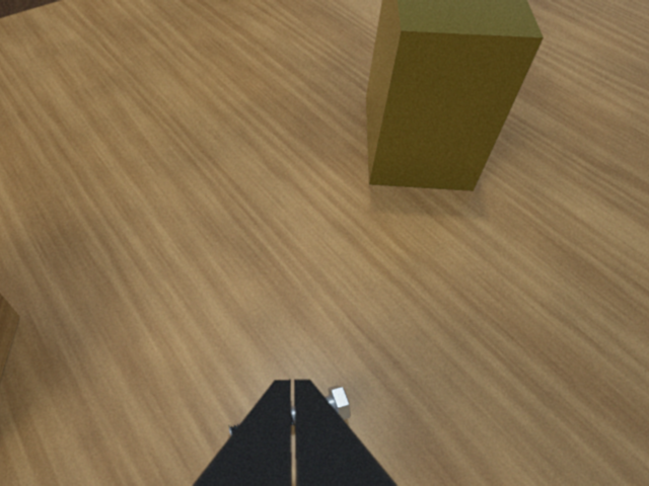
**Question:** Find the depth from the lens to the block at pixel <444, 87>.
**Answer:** Approx. 17.8 cm

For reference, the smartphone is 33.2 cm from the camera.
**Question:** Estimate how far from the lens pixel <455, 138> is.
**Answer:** Approx. 19.7 cm

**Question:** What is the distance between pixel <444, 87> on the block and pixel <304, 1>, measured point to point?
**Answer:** Approx. 17.4 cm

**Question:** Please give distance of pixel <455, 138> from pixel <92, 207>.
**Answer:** Approx. 15 cm

